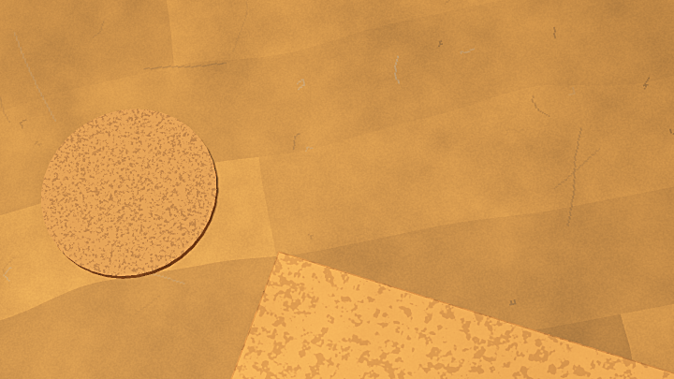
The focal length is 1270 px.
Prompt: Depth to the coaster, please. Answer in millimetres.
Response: 605 mm.

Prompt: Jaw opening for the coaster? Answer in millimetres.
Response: 85 mm.

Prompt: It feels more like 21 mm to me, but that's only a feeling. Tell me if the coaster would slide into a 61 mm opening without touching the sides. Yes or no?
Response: No.

